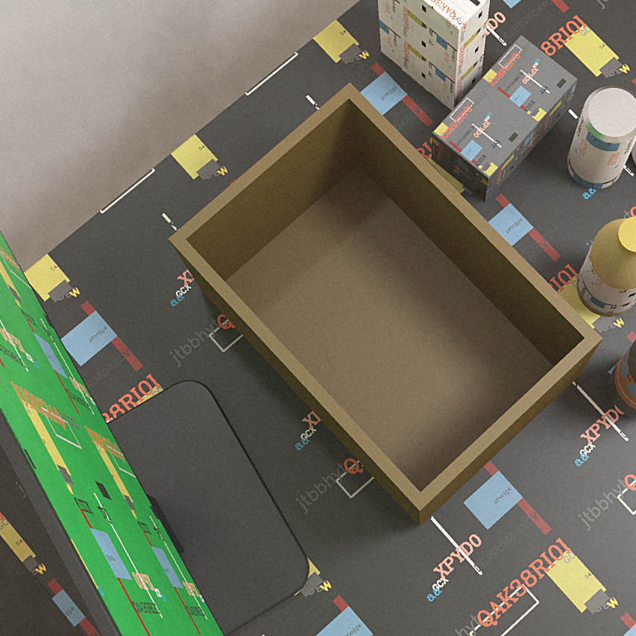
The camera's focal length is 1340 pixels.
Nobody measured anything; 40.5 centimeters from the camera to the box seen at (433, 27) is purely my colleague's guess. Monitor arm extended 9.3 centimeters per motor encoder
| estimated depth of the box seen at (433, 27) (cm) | 115.3 |
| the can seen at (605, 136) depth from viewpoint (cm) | 114.9 |
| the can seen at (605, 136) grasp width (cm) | 5.1 |
